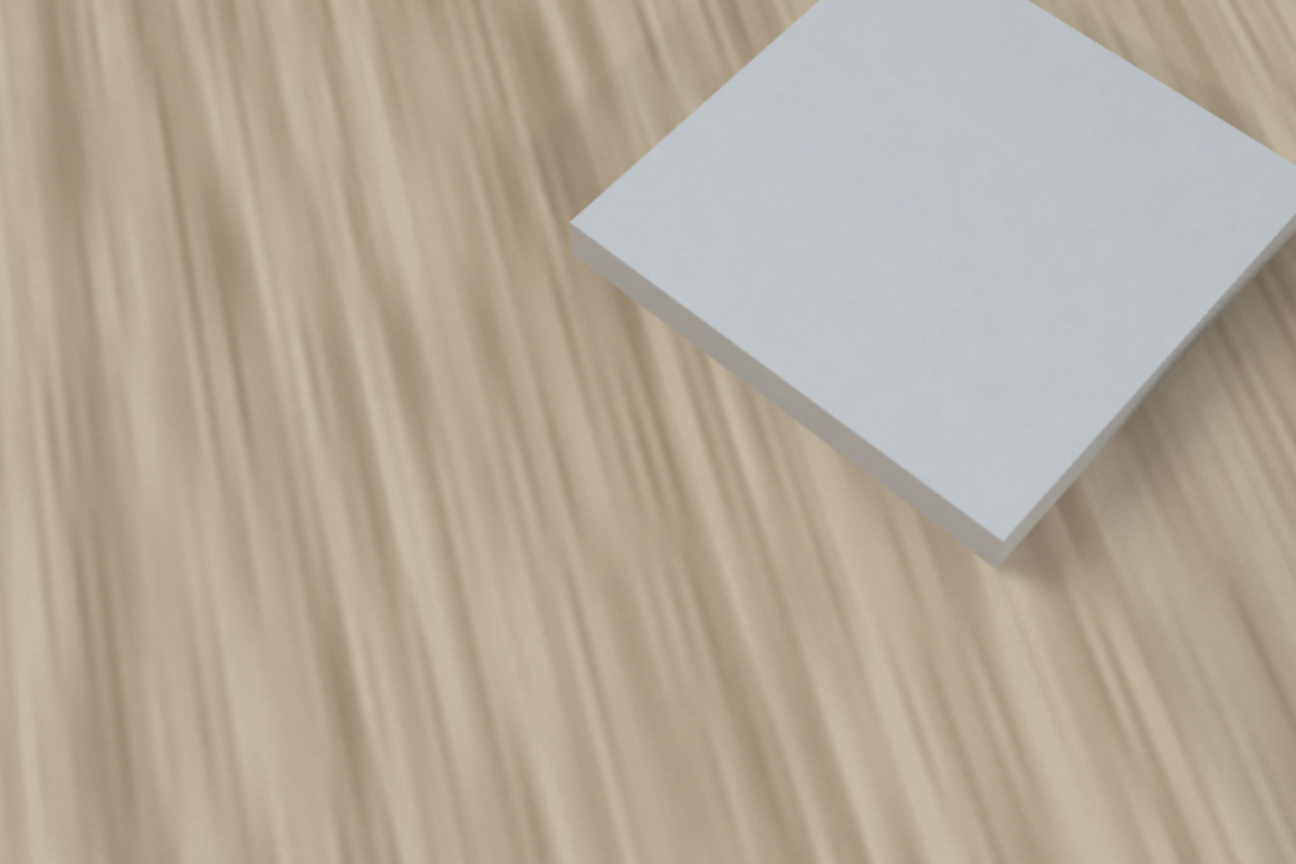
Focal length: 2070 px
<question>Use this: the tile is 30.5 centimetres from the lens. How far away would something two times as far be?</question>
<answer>61 centimetres.</answer>
